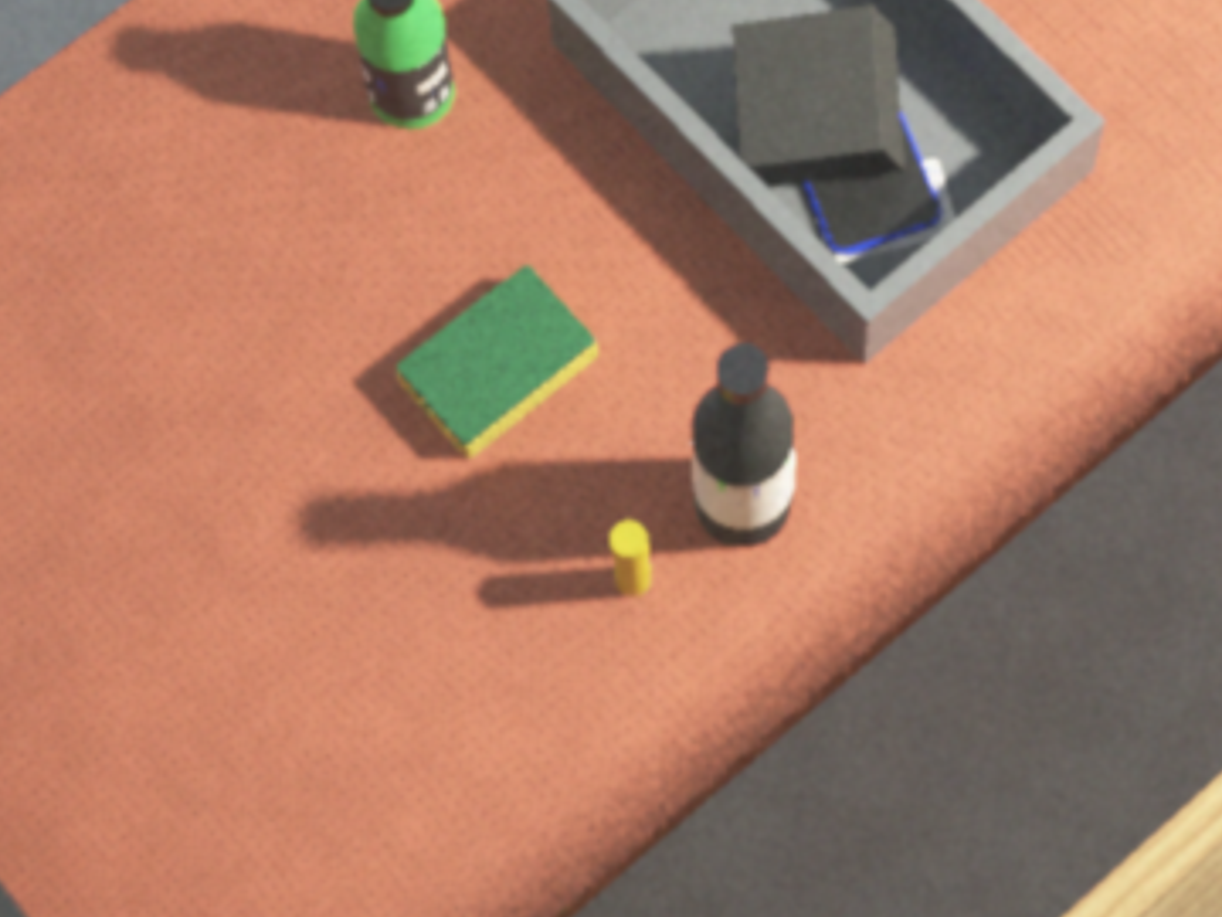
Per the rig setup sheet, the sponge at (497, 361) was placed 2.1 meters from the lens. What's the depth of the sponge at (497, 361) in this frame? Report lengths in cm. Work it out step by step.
Distance from the camera ≈ 210.0 cm, as given
Answer: 210.0 cm
